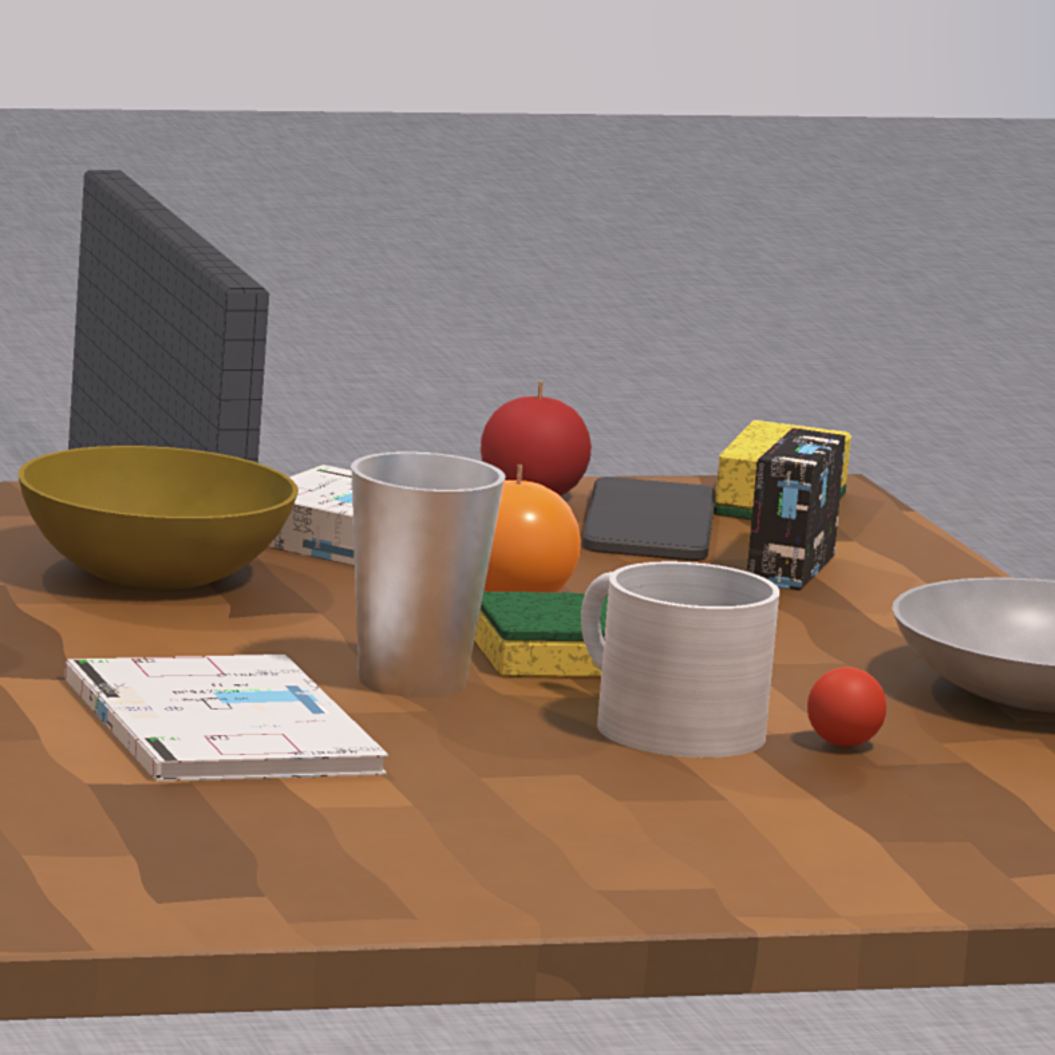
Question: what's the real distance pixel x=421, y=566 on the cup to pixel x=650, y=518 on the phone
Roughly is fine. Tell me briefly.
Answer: Roughly 0.4 meters in a straight line.

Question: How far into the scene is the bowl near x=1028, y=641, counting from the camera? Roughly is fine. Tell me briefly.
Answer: 3 meters or so.

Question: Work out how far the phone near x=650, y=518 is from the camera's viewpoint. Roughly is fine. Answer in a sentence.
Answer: Its depth is about 3.2 meters.

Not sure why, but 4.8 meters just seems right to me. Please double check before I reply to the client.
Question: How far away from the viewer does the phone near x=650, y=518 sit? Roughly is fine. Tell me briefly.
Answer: About 3.2 meters.

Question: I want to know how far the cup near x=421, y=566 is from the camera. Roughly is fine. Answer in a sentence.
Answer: The camera is 2.8 meters from the cup near x=421, y=566.

